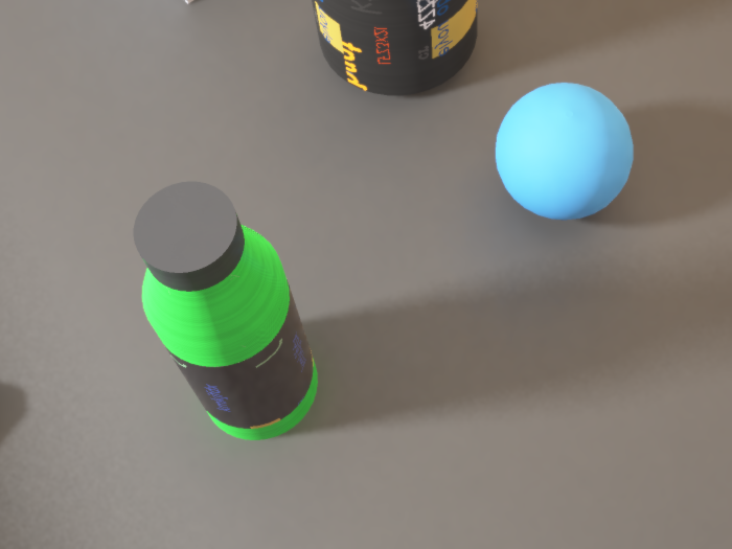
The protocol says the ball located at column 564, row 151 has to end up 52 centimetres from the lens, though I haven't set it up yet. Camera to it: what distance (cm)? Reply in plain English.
It's roughly 43 centimetres from the lens.

